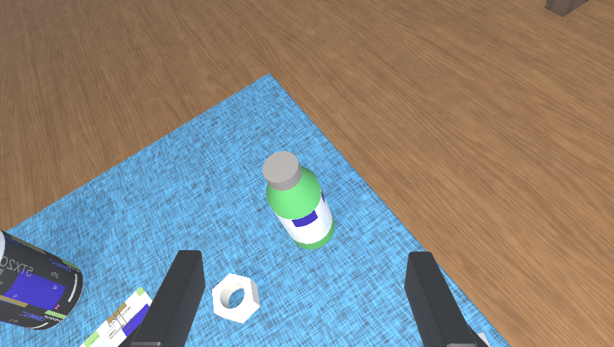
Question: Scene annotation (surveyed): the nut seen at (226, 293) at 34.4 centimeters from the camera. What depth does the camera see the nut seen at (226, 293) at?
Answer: The stated value is 34.4 centimeters.

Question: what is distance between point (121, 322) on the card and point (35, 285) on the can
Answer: I get 7.9 centimeters.

